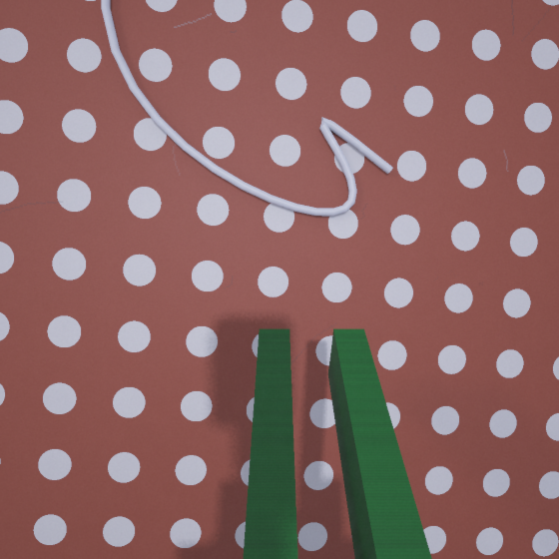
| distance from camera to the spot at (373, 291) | 0.169 metres |
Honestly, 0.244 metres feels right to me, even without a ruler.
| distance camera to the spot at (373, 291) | 0.169 metres |
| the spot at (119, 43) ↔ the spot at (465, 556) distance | 0.299 metres |
